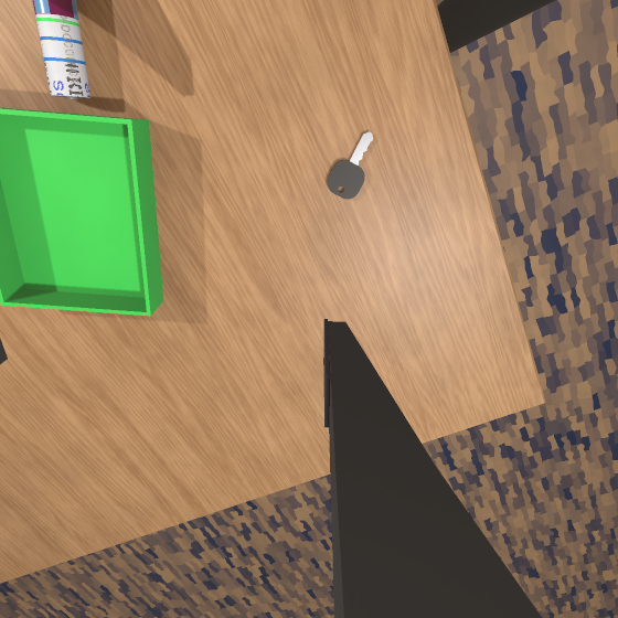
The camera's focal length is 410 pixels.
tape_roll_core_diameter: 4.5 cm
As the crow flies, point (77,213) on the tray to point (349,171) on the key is 18.7 cm.
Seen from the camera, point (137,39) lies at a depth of 23.9 cm.
